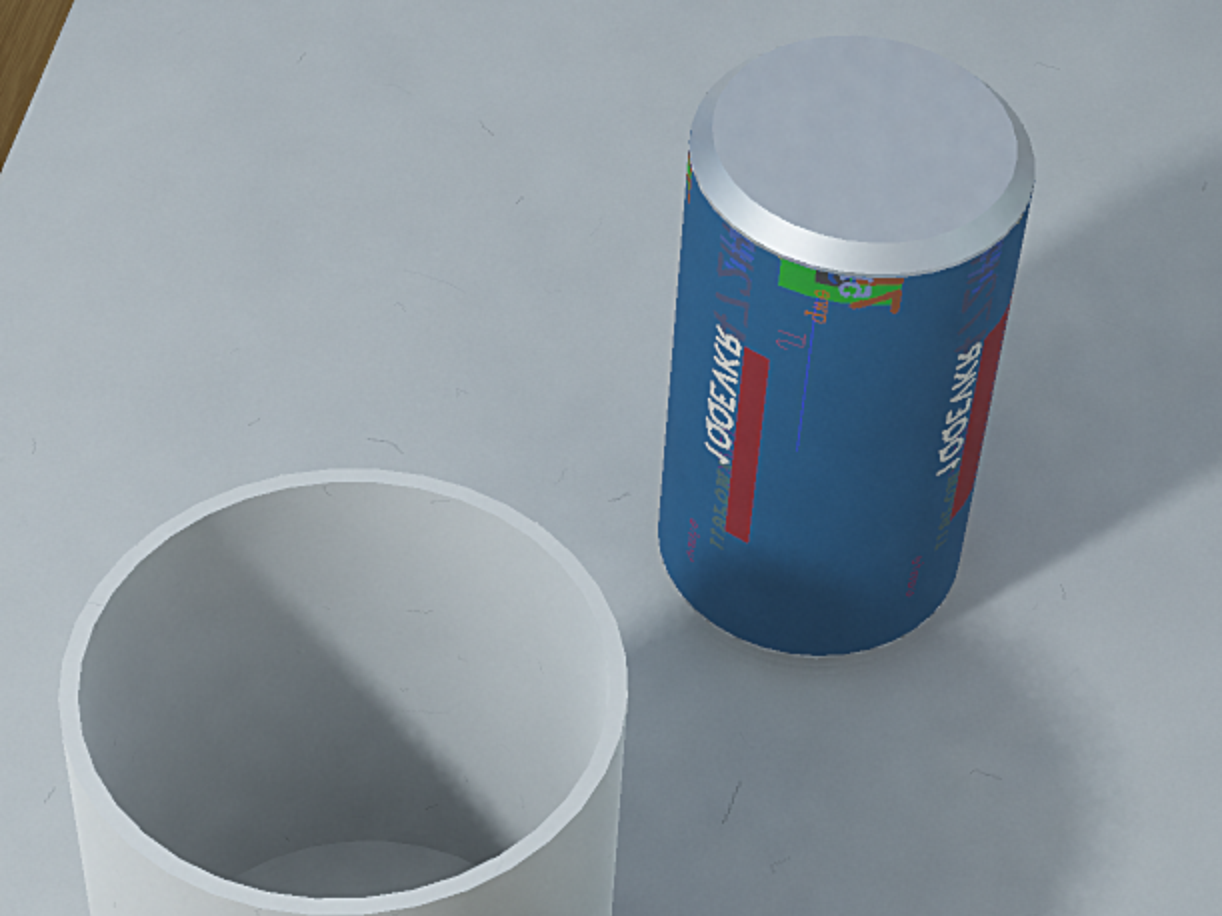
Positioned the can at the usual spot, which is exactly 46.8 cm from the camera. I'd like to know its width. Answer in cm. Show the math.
Distance from the camera = 46.8 cm (from the question)
Opposite edges: (675, 333), (998, 360)
Size in the image = sqrt((998 - 675)^2 + (360 - 333)^2) = 324 px
Focal length: about 3030 px
Real size = distance from the camera * size in the image / focal length = 46.8 * 324 / 3030 = 5.0 cm
